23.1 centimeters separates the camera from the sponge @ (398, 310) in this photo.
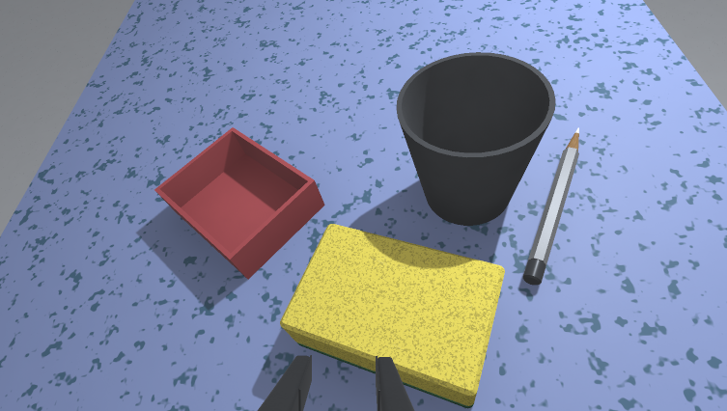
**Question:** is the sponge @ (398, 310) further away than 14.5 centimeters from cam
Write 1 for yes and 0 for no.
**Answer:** 1

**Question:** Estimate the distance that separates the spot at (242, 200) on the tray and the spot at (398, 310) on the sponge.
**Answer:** Roughly 17.8 centimeters

